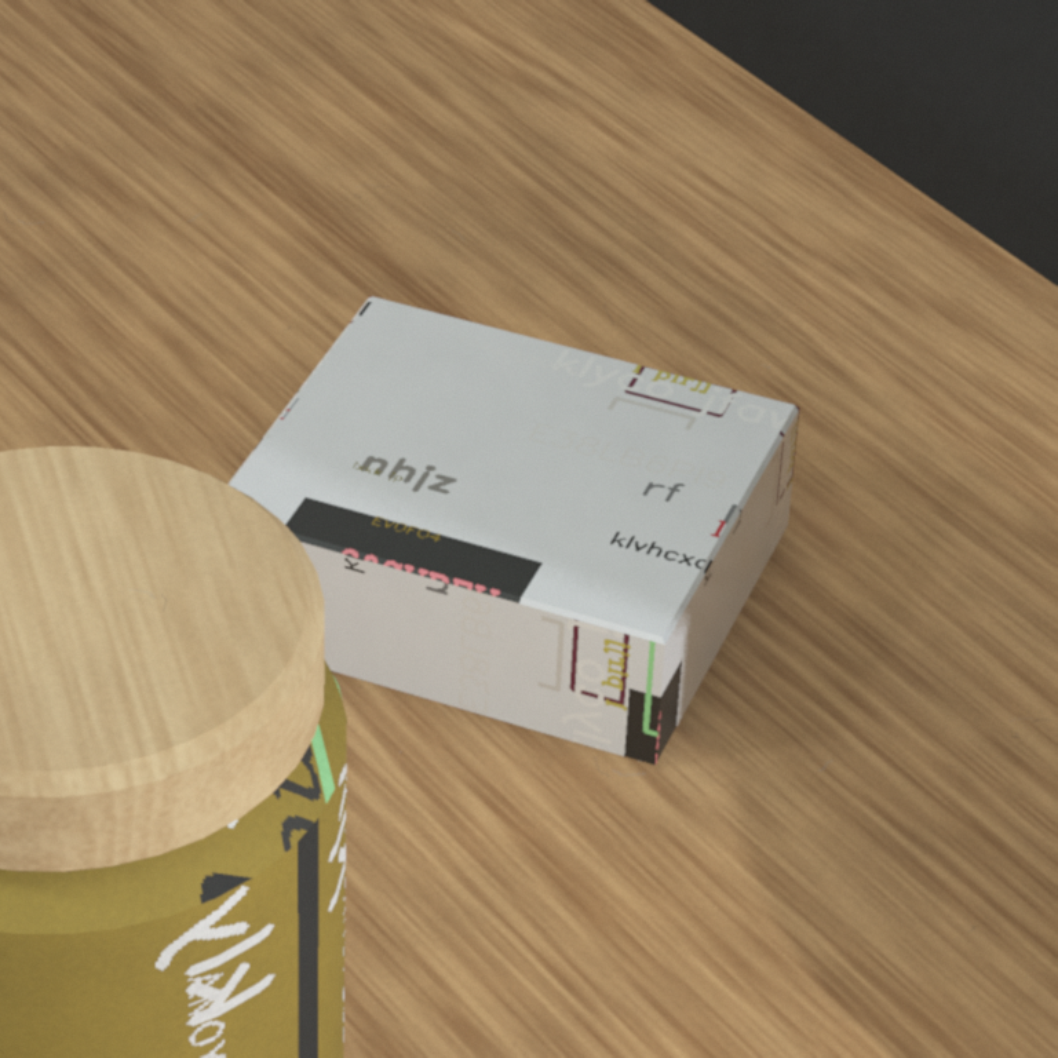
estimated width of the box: 9 cm
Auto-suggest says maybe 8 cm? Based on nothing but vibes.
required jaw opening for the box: 9 cm
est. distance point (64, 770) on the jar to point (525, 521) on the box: 24 cm
